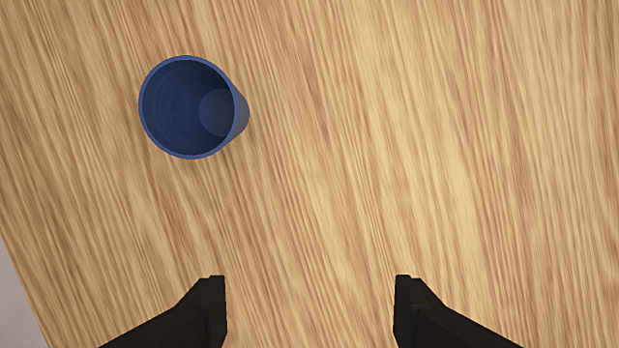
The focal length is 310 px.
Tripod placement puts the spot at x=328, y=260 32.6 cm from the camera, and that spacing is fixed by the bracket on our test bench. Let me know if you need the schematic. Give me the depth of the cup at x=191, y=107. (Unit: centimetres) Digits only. 29
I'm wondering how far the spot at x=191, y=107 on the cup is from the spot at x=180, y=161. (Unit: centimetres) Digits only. 5.9
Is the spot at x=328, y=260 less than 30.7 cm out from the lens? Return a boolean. false
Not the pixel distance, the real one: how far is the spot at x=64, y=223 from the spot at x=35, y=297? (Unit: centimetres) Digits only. 9.5
